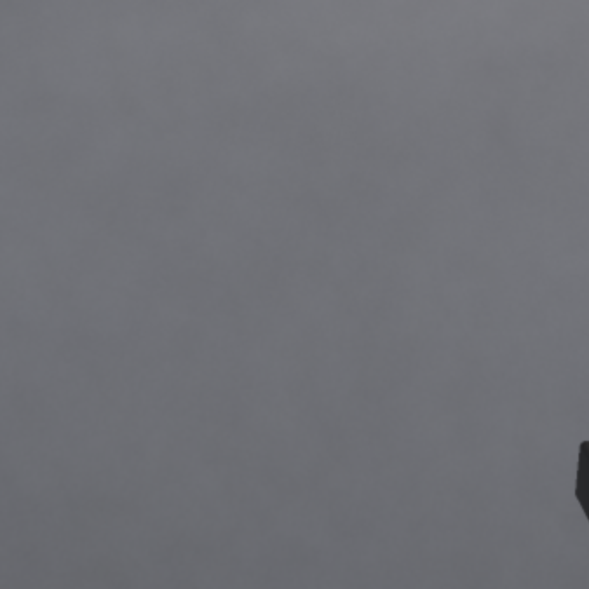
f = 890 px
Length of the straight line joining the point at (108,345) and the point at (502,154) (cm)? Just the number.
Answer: 7
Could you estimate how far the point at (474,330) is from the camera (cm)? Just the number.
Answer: 13.8
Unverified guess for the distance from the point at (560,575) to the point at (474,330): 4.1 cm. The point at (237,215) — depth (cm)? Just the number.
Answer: 14.1
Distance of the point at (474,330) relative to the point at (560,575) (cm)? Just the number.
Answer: 3.7
